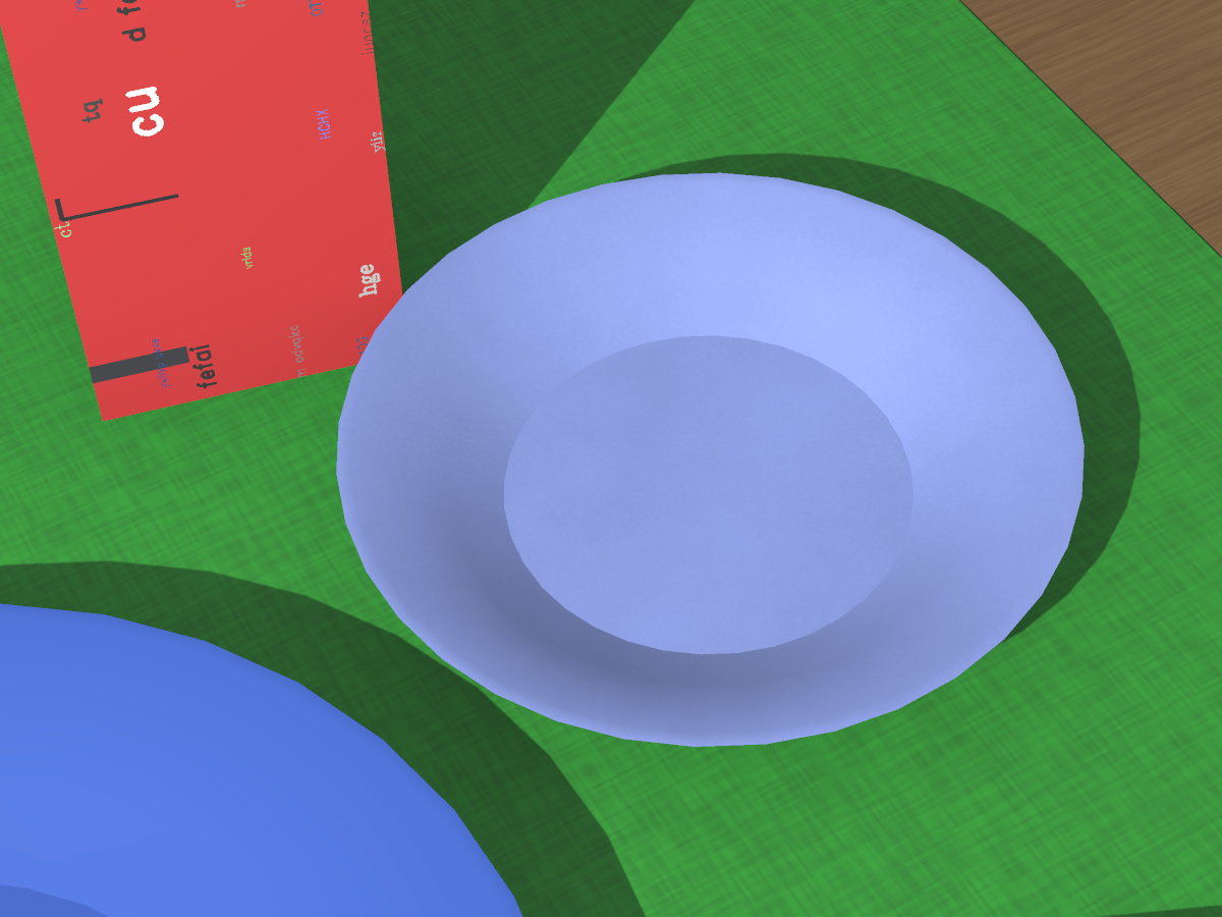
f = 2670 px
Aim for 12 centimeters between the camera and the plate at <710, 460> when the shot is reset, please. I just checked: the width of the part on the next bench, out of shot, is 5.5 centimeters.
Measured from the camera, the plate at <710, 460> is 59.5 centimeters away.
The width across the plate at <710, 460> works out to 15.9 centimeters.
